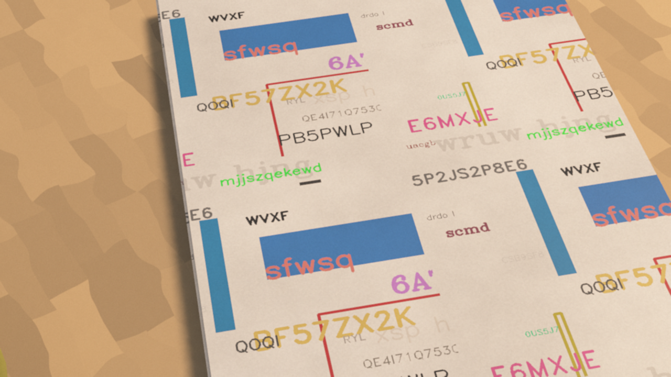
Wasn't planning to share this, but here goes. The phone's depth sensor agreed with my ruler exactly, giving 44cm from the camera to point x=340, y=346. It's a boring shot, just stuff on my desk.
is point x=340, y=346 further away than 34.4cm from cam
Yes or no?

yes

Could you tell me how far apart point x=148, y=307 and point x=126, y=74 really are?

14.1cm

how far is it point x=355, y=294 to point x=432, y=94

11.8cm

